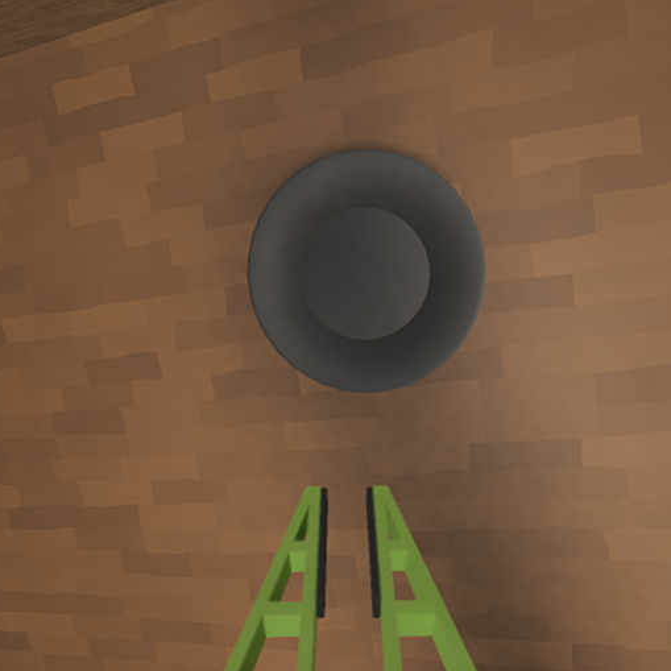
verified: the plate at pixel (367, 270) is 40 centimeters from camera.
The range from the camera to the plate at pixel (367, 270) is 40 centimeters.
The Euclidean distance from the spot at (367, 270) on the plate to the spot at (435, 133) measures 12.3 centimeters.
